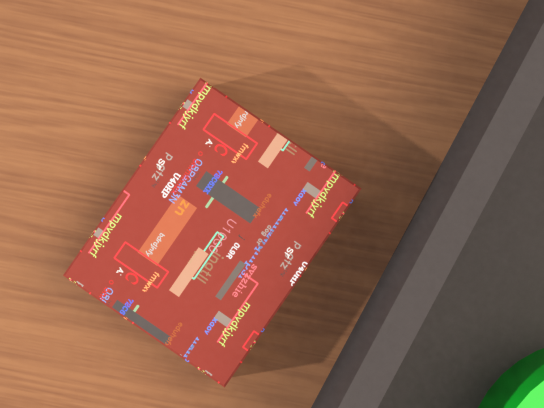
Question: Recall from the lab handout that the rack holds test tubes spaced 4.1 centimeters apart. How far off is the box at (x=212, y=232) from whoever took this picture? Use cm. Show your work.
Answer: True size ≈ 7.4 cm
Endpoints: (131, 176), (292, 287)
Size in the image = √((292 - 131)² + (287 - 176)²) = 196 px
Focal length ≈ 1090 px
Depth = focal length × true size / size in the image = 1090 × 7.4 / 196 = 41.2 cm
